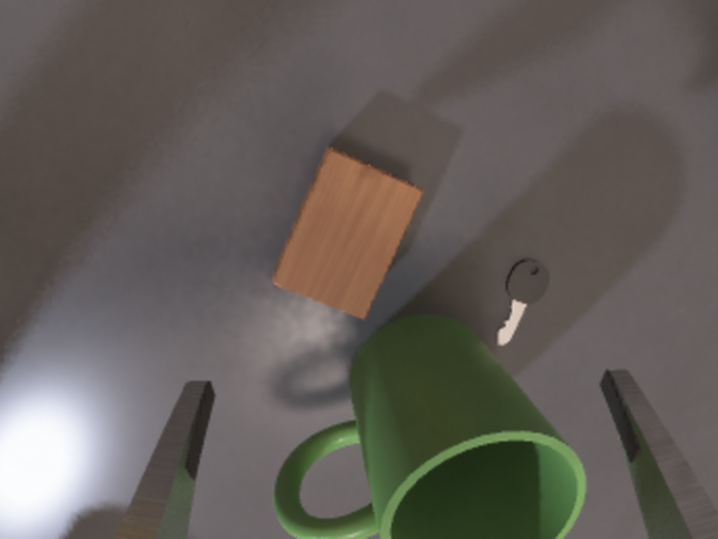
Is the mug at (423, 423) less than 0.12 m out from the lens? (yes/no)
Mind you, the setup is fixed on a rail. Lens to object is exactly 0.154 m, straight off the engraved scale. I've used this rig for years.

No.

